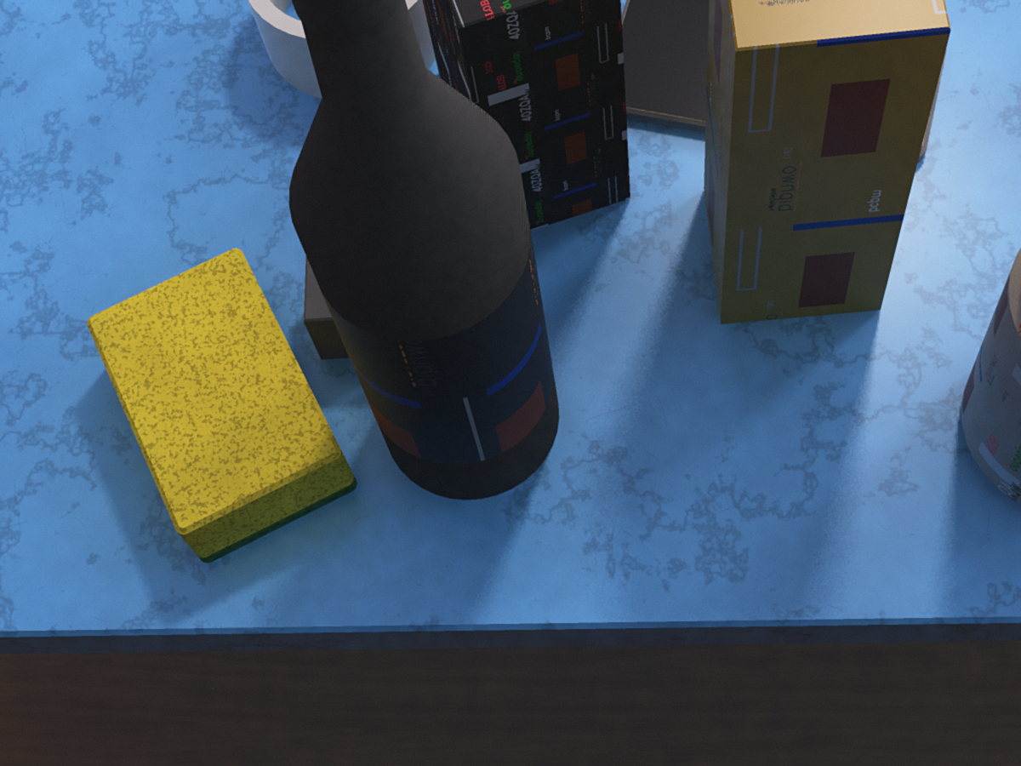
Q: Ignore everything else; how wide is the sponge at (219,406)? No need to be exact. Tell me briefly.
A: 7cm wide.
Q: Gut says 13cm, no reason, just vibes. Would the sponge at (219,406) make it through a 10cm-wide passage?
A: yes
